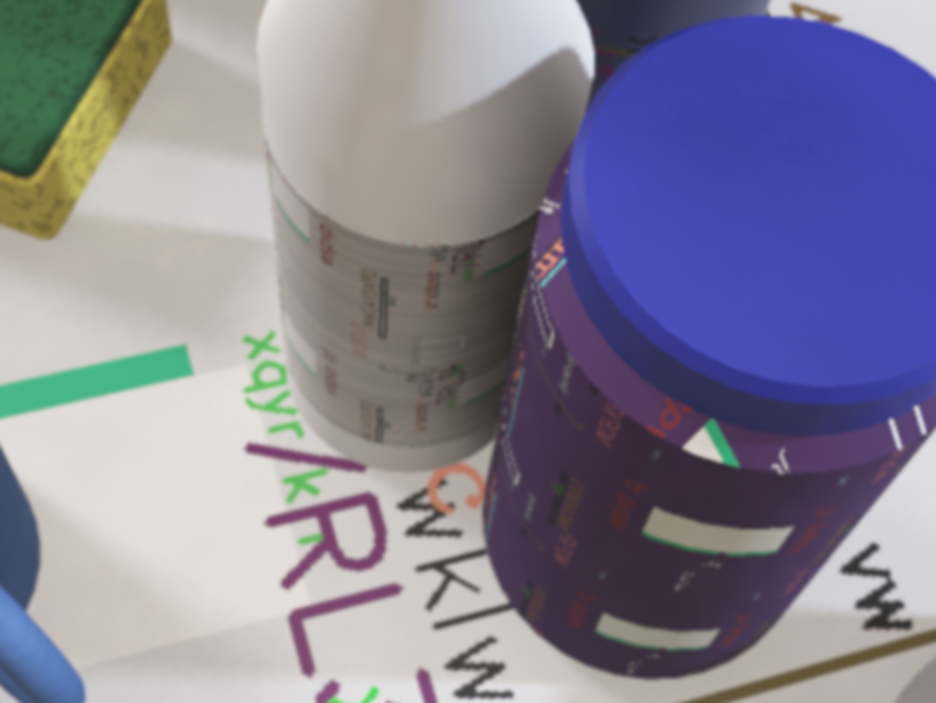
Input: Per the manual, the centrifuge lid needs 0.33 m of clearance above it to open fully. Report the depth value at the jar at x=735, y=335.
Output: Depth: 0.222 m.
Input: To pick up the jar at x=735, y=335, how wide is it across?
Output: Close to 0.07 m.
